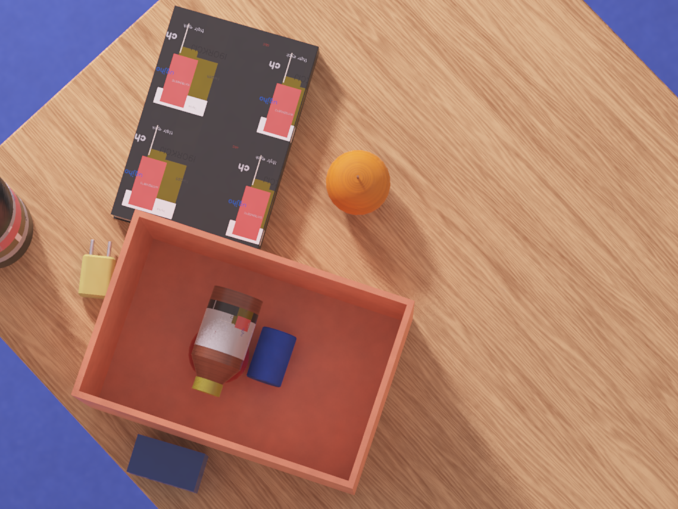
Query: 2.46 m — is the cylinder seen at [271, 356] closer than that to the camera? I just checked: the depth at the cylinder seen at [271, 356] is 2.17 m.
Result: yes
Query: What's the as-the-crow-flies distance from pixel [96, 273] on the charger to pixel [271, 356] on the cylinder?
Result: 0.17 m
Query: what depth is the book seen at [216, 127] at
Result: 2.21 m
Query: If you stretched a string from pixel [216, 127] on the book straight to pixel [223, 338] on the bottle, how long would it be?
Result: 0.2 m
